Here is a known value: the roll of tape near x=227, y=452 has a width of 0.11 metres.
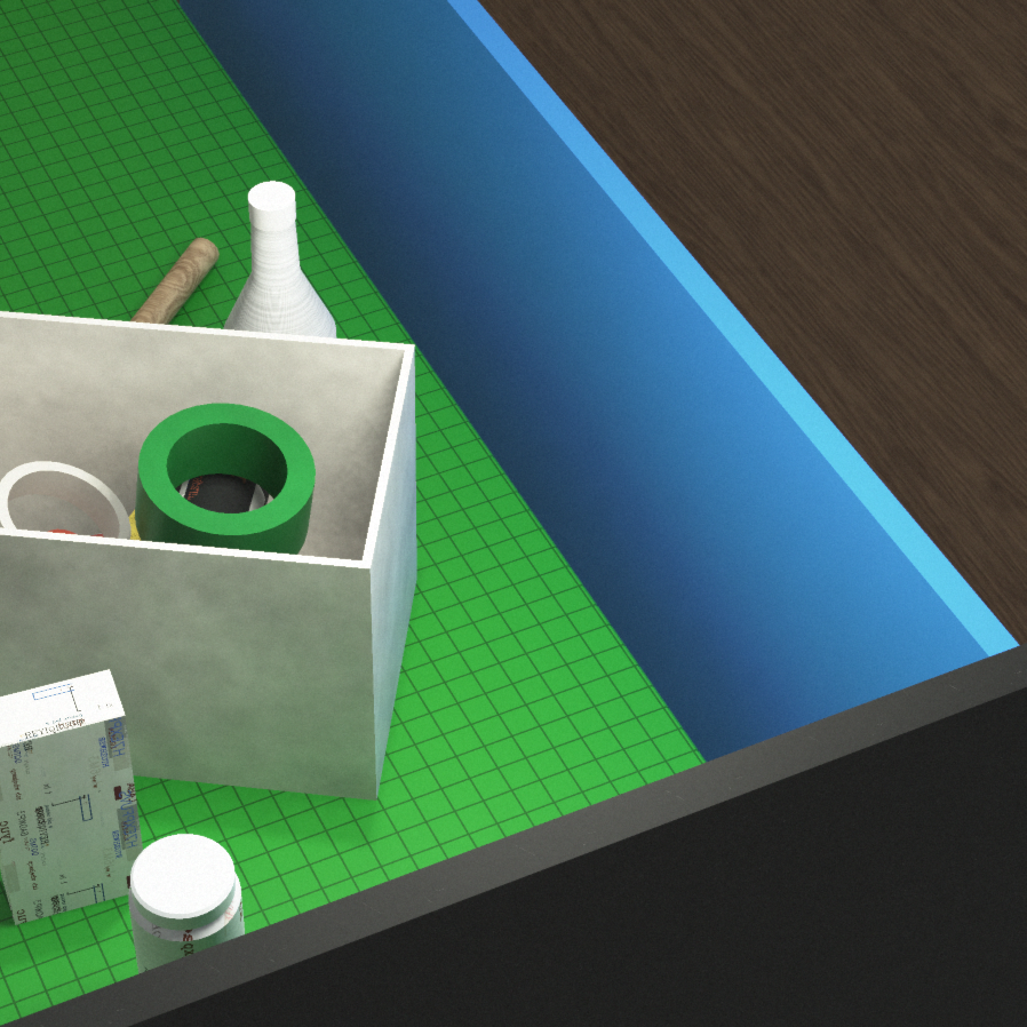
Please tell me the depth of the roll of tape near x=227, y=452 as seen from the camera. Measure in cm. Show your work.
Physical size = 11.0 cm (your figure)
Edge pixels: (139, 467), (313, 483)
Size in pixels = sqrt((313 - 139)^2 + (483 - 467)^2) = 175 px
Focal length: about 2610 px
Distance = focal length * physical size / size in pixels = 2610 * 11.0 / 175 = 164.1 cm
